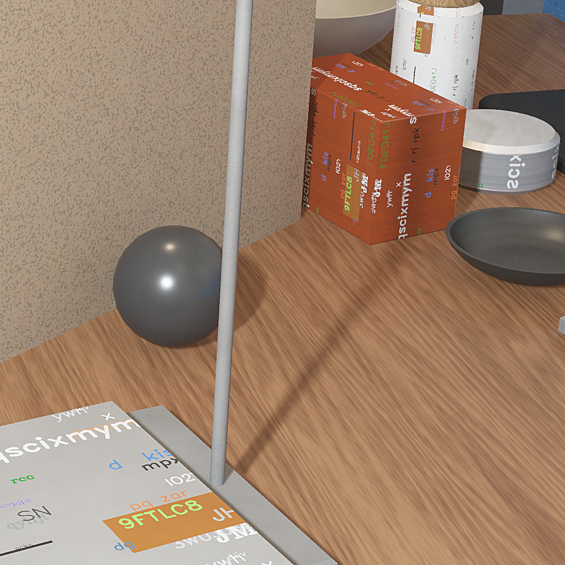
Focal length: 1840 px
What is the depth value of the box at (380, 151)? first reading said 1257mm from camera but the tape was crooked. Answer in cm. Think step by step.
Actual size ≈ 10.1 cm
Opposite edges: (305, 145), (461, 156)
Size in pixels = √((461 - 305)² + (156 - 145)²) = 156 px
Distance from the camera = focal length × actual size / size in pixels = 1840 × 10.1 / 156 = 119.1 cm
